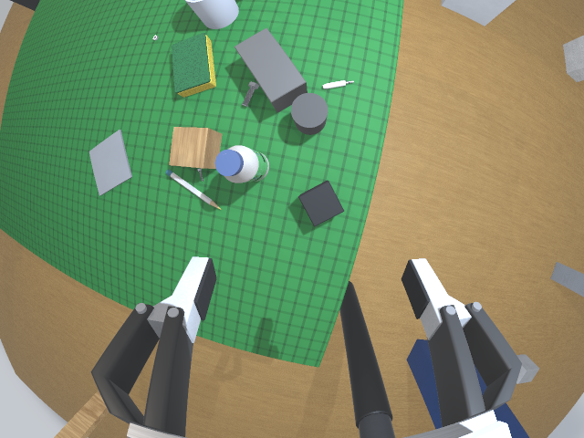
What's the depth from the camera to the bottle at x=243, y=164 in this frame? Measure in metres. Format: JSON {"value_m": 0.29}
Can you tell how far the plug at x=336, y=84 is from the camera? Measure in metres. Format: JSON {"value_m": 0.36}
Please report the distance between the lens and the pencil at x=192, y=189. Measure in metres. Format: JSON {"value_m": 0.41}
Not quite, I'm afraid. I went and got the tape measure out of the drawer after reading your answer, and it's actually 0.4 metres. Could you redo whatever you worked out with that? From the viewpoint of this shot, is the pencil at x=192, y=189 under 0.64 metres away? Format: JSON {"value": true}
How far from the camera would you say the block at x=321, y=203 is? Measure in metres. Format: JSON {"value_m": 0.35}
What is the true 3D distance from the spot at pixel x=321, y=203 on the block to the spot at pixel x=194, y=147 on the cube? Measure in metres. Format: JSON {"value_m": 0.19}
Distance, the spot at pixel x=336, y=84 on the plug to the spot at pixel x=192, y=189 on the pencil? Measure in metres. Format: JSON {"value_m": 0.28}
